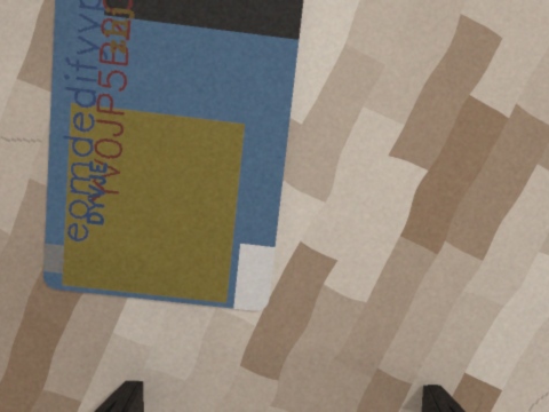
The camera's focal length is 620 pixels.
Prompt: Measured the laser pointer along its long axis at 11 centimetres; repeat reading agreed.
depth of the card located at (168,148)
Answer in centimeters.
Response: 14 centimetres.

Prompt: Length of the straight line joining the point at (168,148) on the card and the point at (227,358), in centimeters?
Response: 5 centimetres.

